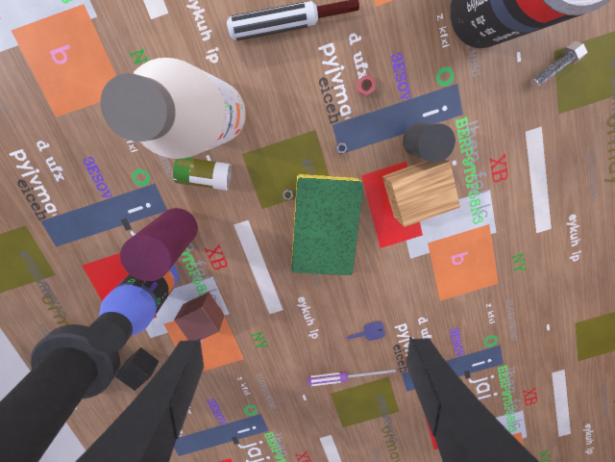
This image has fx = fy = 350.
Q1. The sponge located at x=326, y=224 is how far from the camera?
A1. 350 mm.

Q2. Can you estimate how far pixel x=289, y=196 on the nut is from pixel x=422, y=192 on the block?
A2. 131 mm.

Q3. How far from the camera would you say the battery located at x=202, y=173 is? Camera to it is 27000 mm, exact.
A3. 27000 mm can't be right. It looks like about 329 mm.

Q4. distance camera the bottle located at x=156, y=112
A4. 164 mm.

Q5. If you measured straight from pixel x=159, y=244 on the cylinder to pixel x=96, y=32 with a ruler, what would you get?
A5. 201 mm.

